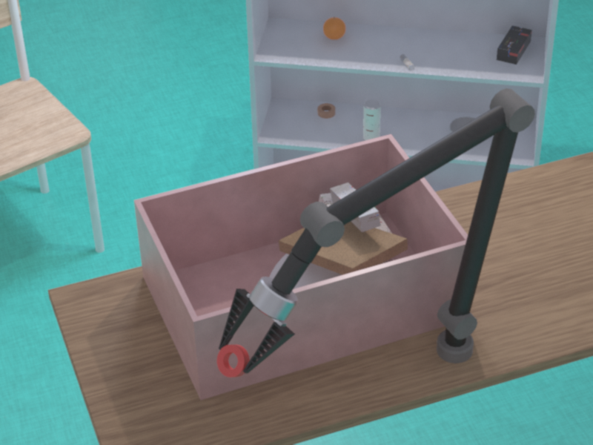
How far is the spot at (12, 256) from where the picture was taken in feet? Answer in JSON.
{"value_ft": 14.7}
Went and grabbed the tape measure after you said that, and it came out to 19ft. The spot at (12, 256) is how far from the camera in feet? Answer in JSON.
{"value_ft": 19}
